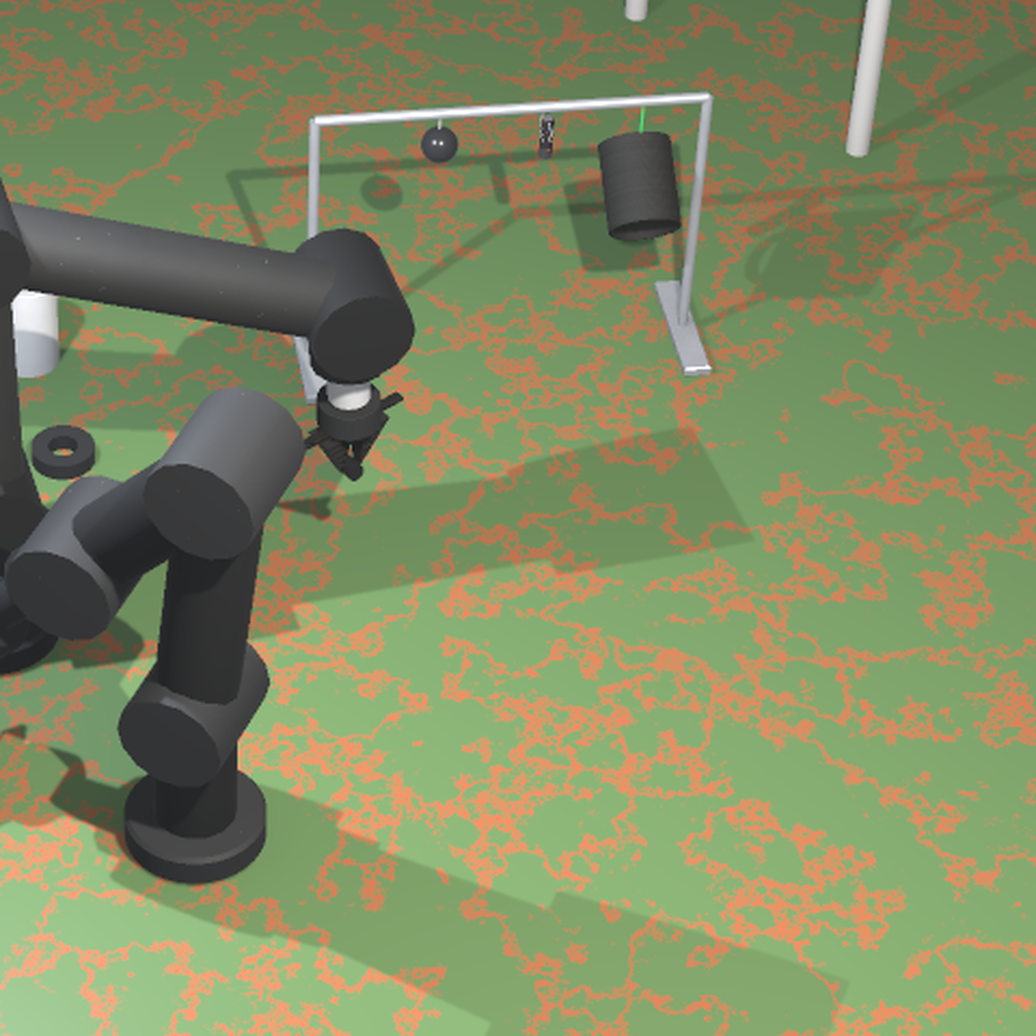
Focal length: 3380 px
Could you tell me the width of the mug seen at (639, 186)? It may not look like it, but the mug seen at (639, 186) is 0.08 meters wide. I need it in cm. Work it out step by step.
True size ≈ 8.0 cm (your figure)
So the width is 8.0 cm.
